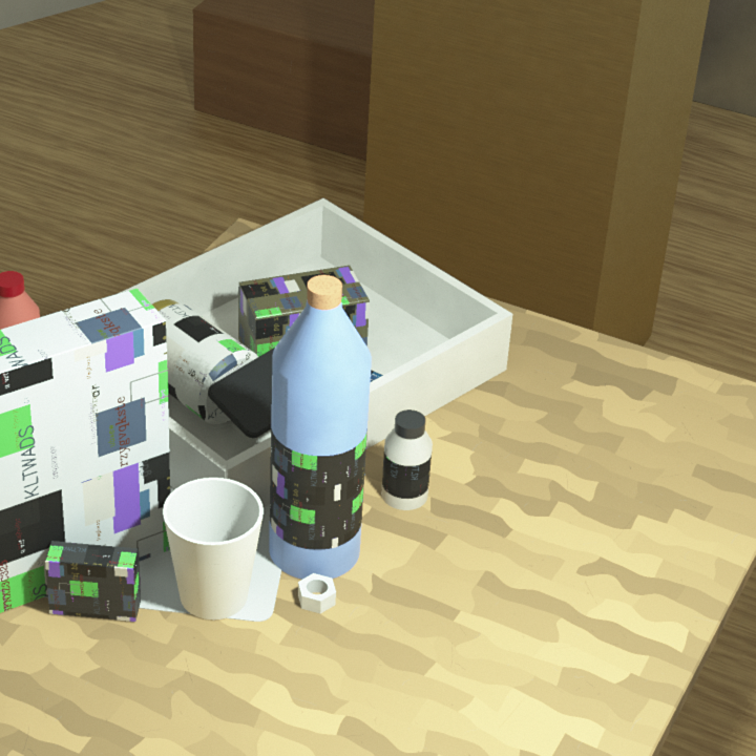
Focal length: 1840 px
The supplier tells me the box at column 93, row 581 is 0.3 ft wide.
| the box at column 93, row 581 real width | 0.3 ft. |
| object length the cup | 0.4 ft. |
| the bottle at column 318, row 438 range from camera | 5.7 ft. |
